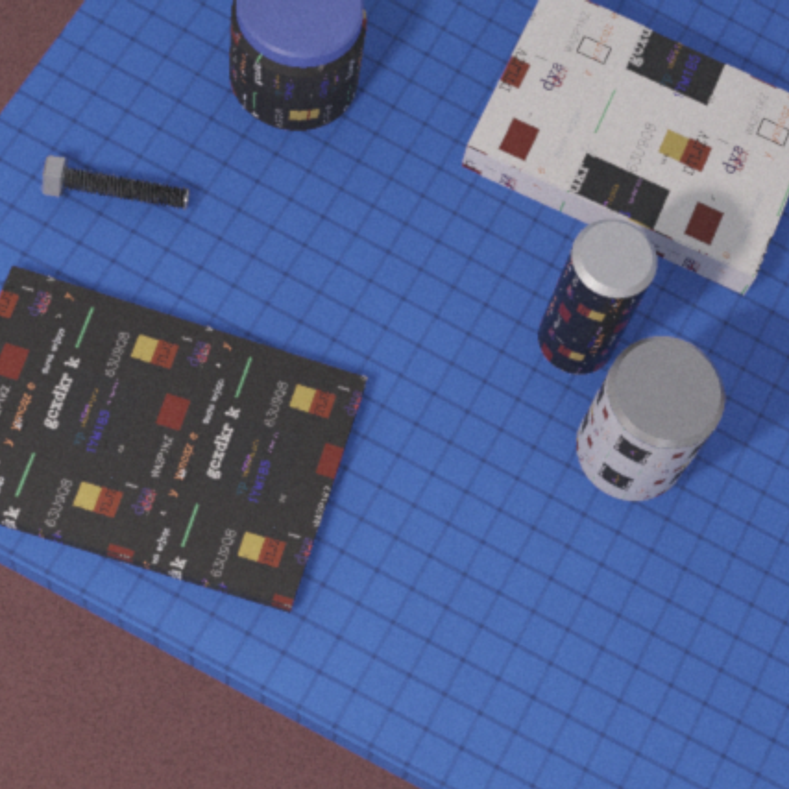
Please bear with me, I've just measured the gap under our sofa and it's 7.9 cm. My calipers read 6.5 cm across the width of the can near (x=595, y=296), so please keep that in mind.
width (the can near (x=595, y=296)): 6.5 cm.
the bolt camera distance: 157.9 cm.
